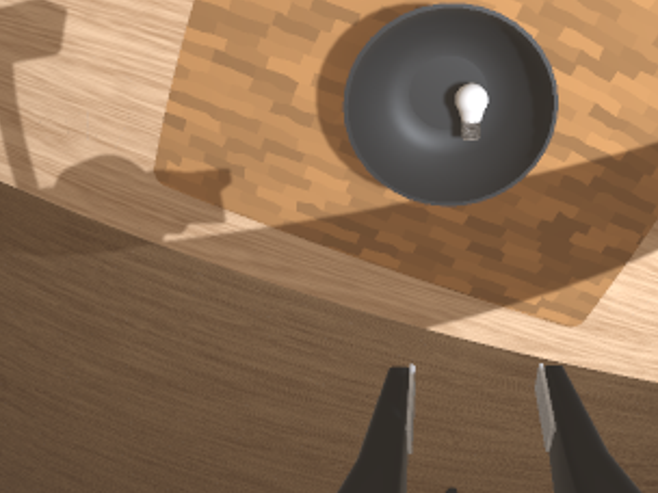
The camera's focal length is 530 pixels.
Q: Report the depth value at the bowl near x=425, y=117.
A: 36.8 cm.
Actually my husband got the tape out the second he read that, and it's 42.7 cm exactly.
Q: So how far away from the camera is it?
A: 42.7 cm.
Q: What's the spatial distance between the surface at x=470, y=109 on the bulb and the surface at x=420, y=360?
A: 148 cm.
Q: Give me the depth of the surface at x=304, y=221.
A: 50.6 cm.
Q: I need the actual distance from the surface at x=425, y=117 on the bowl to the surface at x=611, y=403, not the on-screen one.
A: 187.1 cm.
